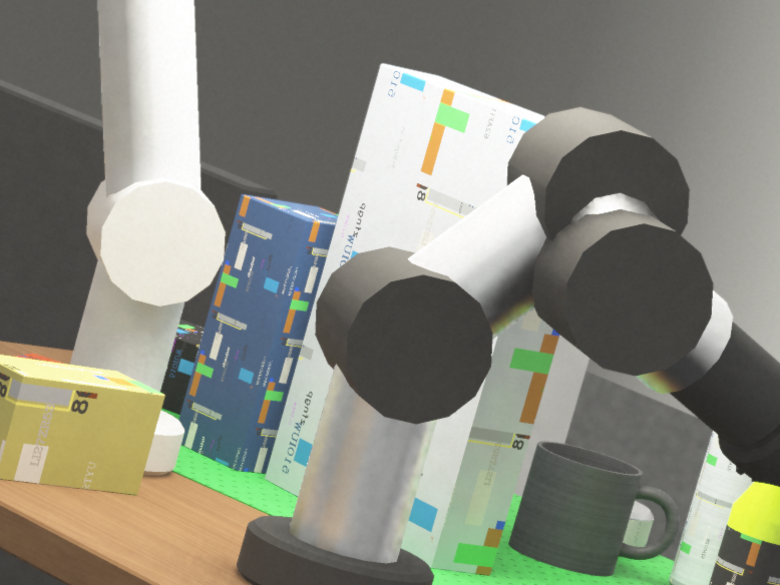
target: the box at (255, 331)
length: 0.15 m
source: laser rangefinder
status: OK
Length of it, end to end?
0.15 m
